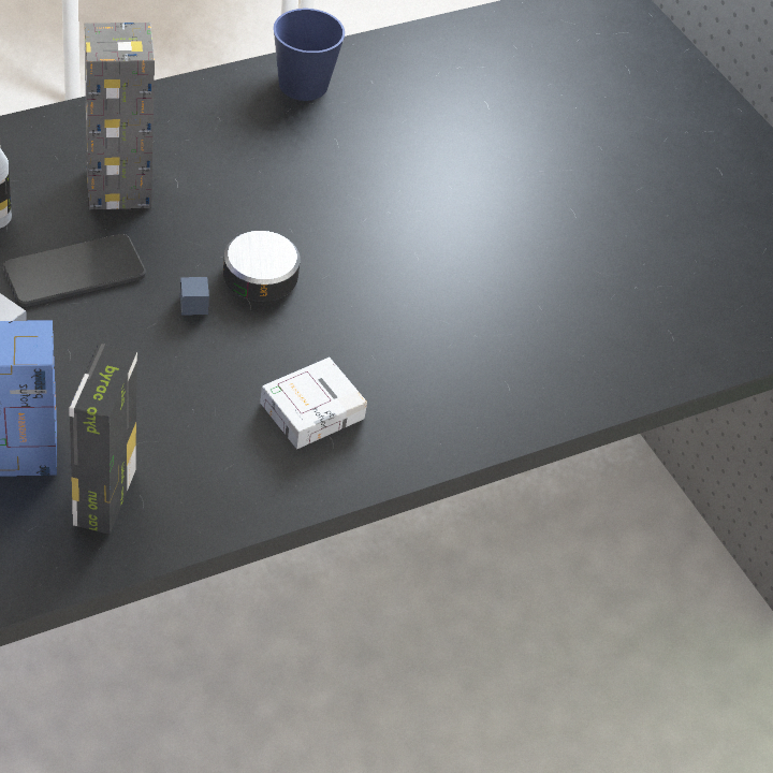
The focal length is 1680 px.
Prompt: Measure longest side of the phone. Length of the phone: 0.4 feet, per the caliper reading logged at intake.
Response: 0.4 feet.

